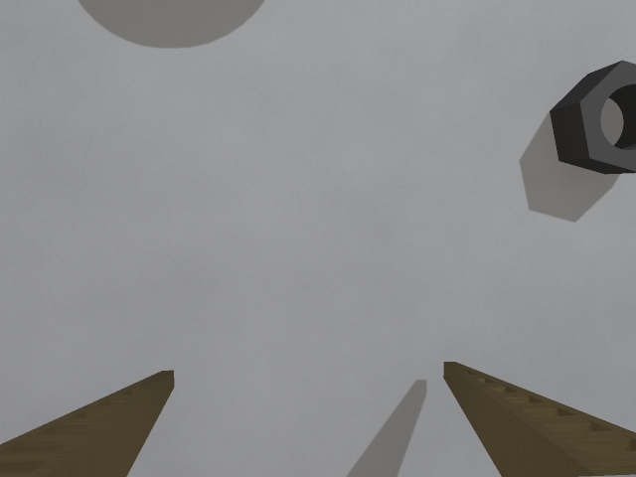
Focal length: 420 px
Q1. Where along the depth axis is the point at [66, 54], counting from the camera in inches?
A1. 4.5

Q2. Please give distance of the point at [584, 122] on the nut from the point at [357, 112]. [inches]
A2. 2.3

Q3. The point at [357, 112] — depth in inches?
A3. 4.7

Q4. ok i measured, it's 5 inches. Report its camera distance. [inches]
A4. 5

